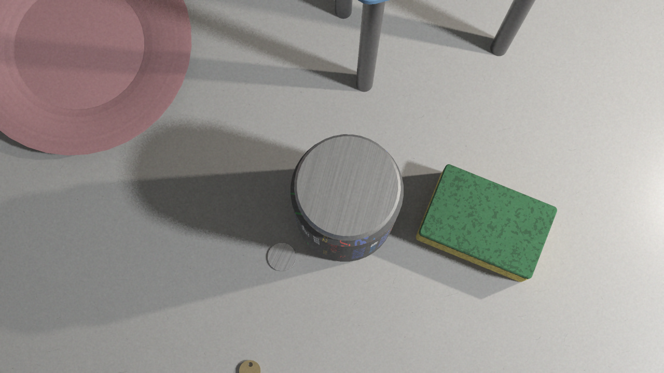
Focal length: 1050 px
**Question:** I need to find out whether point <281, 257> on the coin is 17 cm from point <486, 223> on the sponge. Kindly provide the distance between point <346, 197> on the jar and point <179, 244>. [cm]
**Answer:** about 20.5 cm

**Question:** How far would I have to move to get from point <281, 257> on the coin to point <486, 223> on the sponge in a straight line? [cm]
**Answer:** about 17.8 cm

